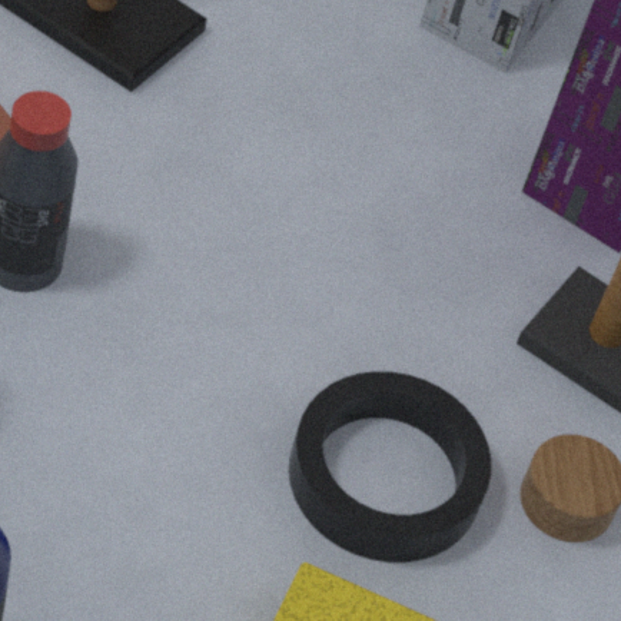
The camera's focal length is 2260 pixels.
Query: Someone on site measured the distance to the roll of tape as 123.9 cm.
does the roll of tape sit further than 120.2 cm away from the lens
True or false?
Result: true
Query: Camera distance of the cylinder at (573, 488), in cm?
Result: 127.9 cm
